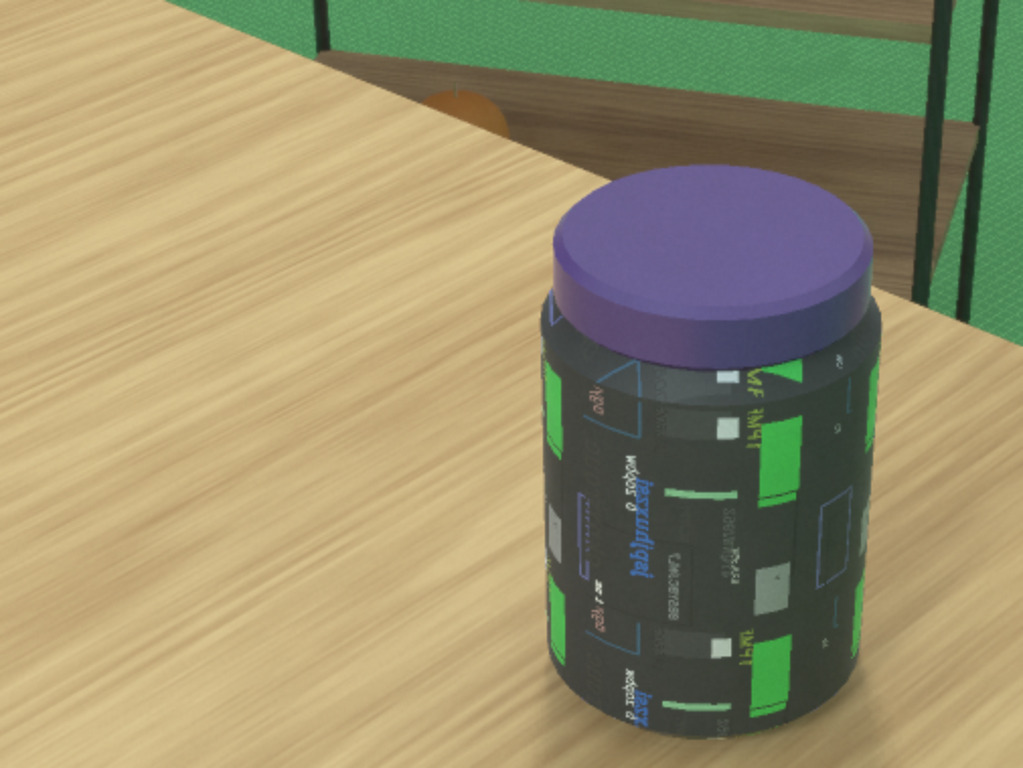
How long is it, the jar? 125 millimetres.
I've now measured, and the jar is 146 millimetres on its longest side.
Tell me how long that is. 146 millimetres.
